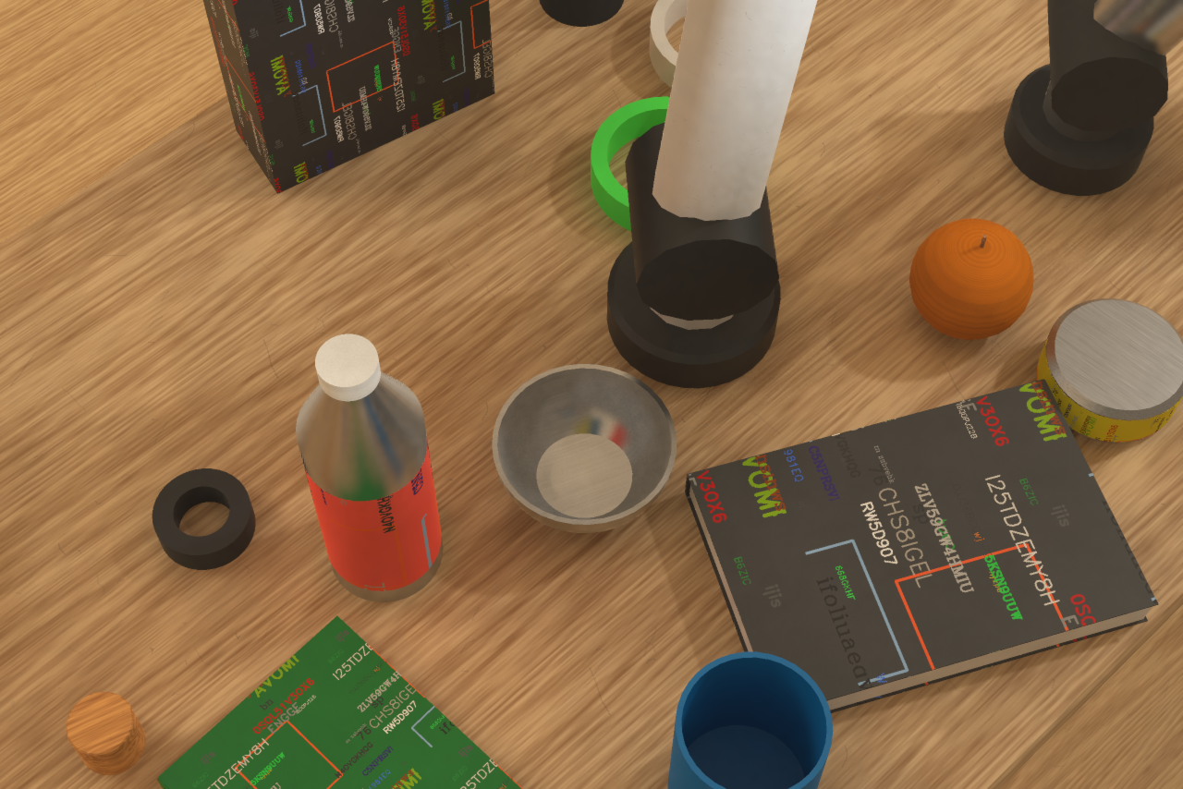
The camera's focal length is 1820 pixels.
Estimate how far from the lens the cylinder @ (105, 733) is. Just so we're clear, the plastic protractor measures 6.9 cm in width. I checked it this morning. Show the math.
Real size ~ 3.4 cm
Edge pixels: (77, 752), (134, 714)
Size in the image = sqrt((134 - 77)**2 + (752 - 714)**2) = 69 px
Depth = focal length * real size / size in the image = 1820 * 3.4 / 69 = 89.7 cm
